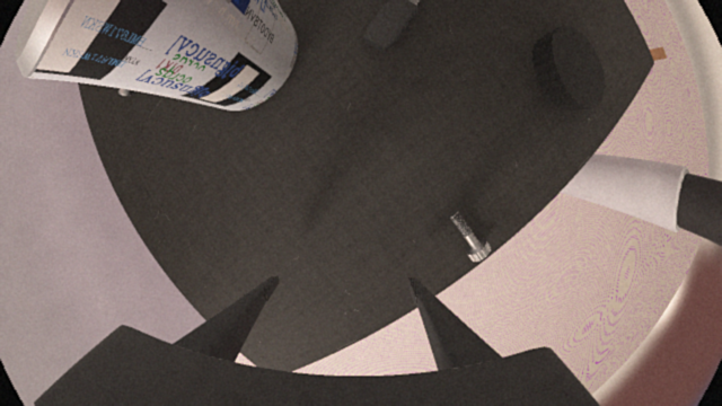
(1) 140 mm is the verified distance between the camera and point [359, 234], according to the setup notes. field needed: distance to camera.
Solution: 140 mm.
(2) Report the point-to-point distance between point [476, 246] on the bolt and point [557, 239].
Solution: Approximately 1351 mm.
